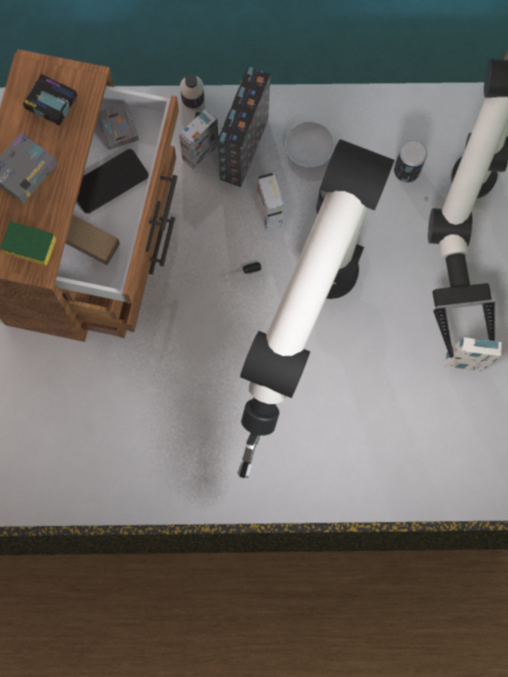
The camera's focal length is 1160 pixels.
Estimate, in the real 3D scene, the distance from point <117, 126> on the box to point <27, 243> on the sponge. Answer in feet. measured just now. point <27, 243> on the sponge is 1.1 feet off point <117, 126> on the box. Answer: 1.1
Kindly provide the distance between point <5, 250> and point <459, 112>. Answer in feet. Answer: 4
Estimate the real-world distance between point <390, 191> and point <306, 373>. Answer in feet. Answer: 1.6
